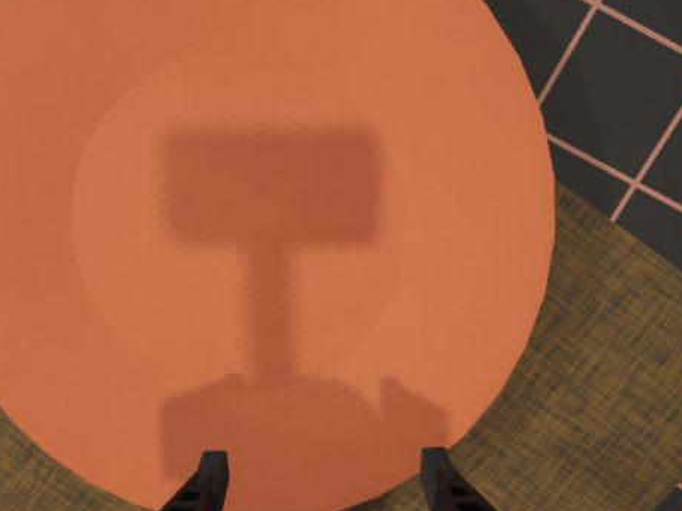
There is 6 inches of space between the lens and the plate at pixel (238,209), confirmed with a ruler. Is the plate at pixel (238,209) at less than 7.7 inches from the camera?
Yep
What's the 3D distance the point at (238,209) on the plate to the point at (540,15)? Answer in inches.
4 inches
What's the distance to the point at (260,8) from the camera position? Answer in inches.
5.7 inches
